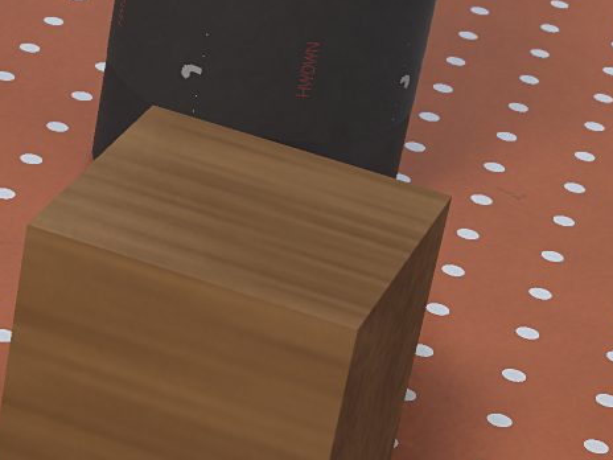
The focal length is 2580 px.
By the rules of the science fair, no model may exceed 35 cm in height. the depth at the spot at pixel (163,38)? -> 33.2 cm
